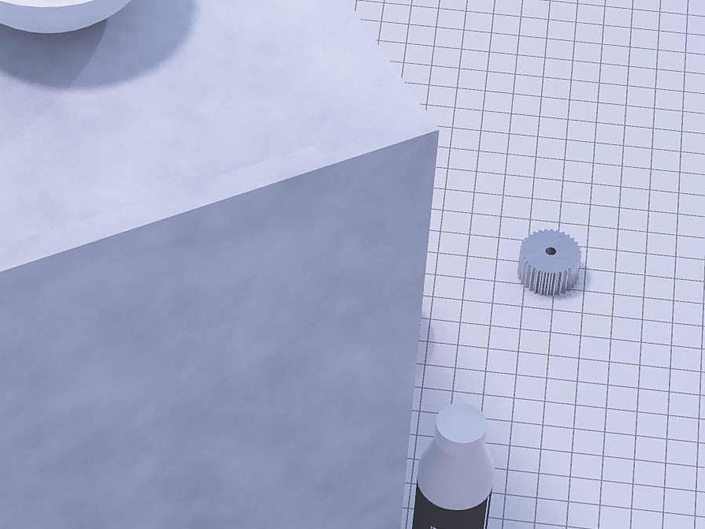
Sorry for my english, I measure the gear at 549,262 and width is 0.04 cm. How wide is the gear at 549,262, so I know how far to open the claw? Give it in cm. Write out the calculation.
0.04 cm can't be right, so I'll go by the picture.
Depth: about 207.1 cm
Edge pixels: (519, 258), (579, 267)
Span in pixels = sqrt((579 - 519)^2 + (267 - 258)^2) = 61 px
Focal length: about 3160 px
Physical span = depth * span in pixels / focal length = 207.1 * 61 / 3160 = 4.0 cm
